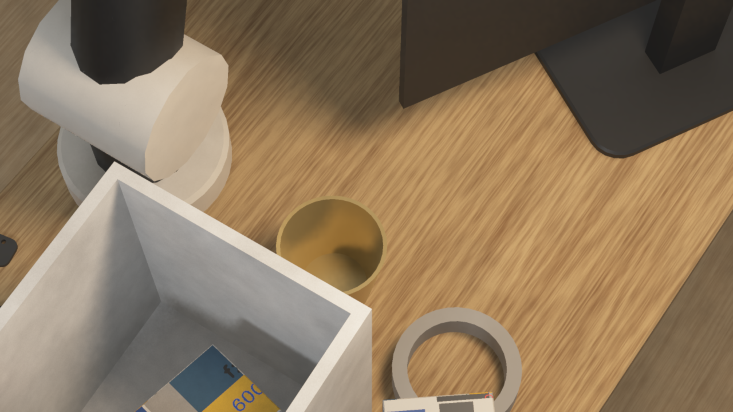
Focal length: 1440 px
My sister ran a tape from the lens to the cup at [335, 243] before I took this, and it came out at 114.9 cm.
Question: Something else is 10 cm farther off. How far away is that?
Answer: 124.9 cm

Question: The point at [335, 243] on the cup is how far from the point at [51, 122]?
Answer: about 123 cm

